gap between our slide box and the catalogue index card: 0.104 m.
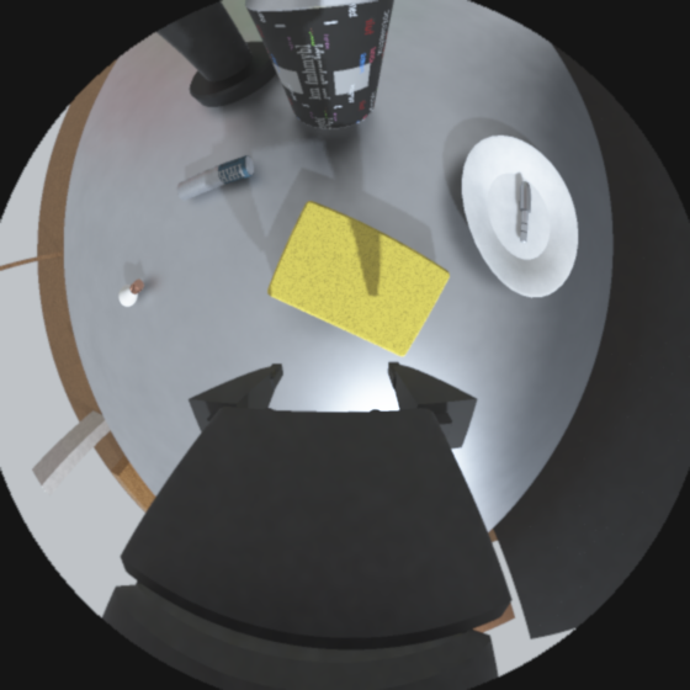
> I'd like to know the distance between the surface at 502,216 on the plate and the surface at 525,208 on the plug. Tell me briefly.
Estimated: 0.025 m.
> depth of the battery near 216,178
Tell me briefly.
Approximately 0.118 m.
